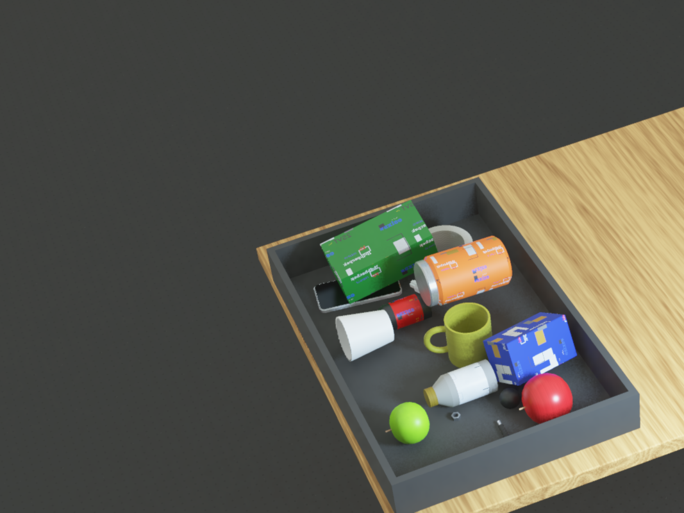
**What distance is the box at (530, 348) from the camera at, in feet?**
8.3ft

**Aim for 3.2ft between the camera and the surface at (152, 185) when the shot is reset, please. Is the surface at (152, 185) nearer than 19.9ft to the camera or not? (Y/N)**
Y

